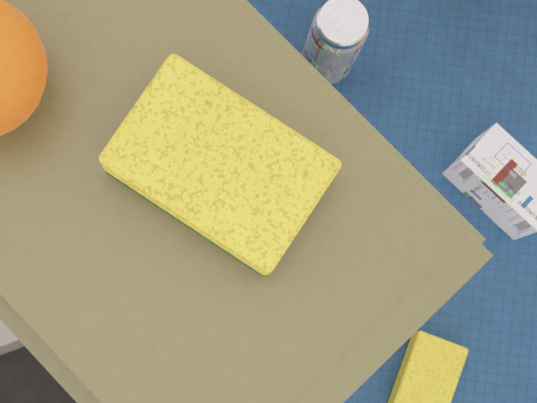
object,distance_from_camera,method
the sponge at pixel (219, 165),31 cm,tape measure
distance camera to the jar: 70.6 cm
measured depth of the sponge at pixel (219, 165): 31 cm
